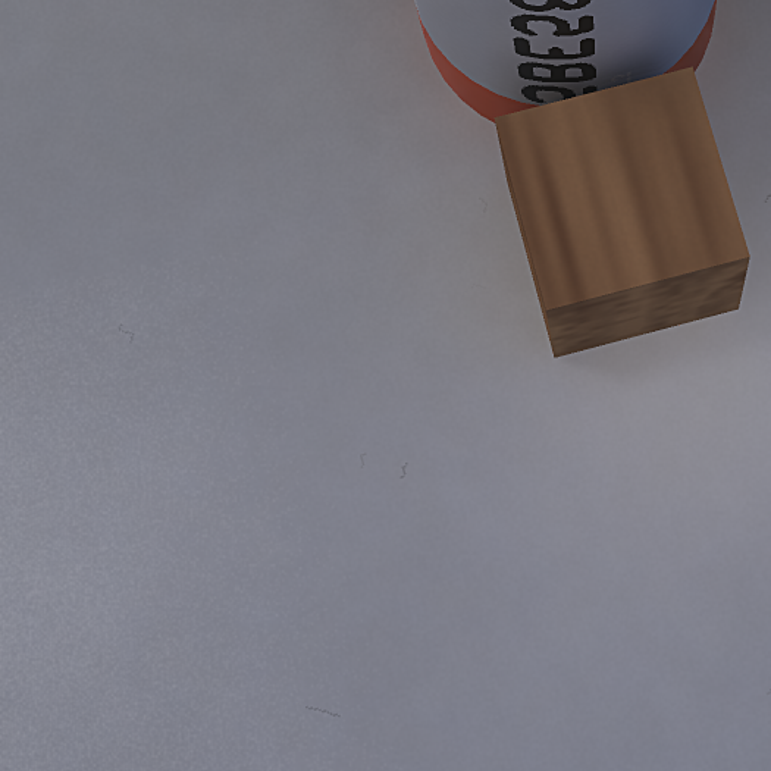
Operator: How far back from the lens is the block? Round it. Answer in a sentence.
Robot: I'd say 0.26 metres.
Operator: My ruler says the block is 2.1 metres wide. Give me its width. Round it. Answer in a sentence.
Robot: Roughly 0.03 metres. The 2.1 metres figure must have the wrong number or unit.
